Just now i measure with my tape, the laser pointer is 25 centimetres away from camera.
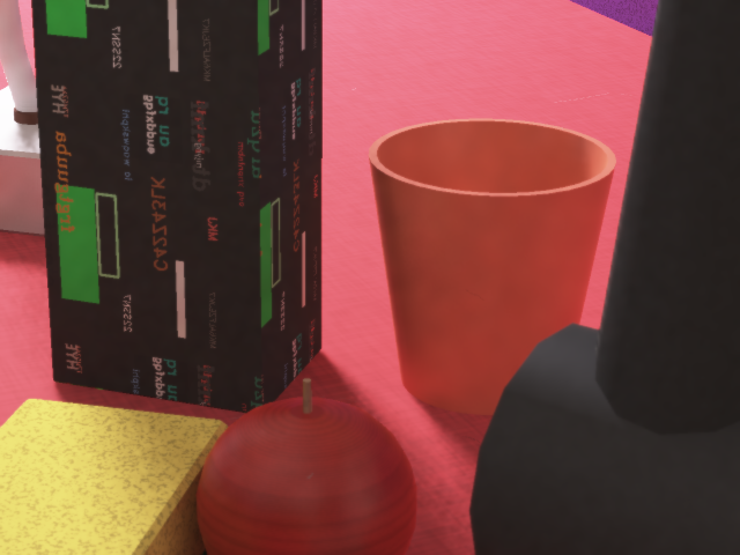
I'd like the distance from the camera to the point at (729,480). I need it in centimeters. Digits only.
34.8
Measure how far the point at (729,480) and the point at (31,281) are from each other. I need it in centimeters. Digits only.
49.8
